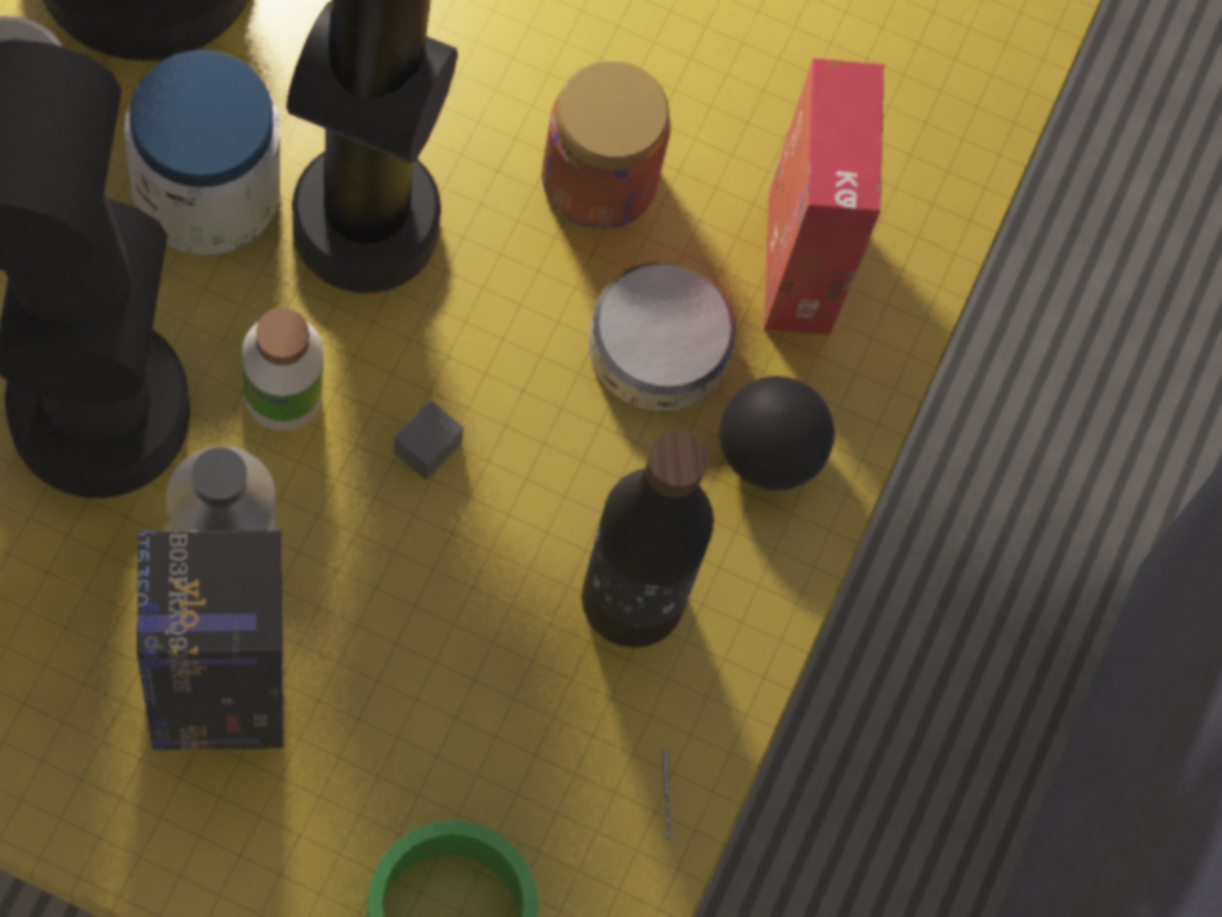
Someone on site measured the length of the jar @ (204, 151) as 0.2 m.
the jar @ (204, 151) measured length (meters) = 0.2
